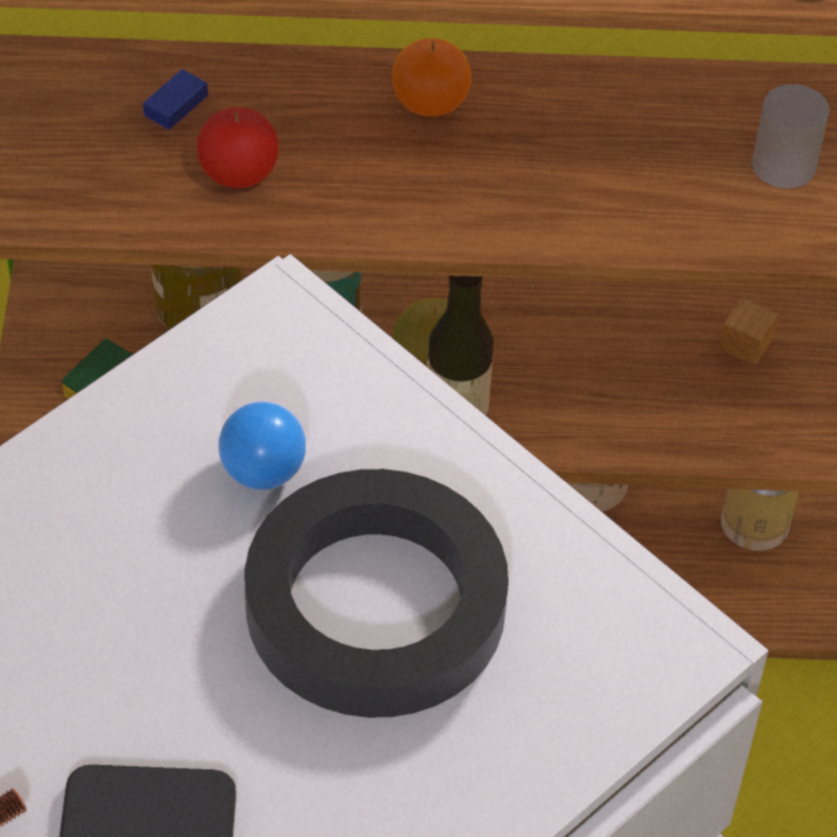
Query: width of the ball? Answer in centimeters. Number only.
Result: 3.9
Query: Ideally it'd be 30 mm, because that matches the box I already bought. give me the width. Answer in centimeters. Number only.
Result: 3.9
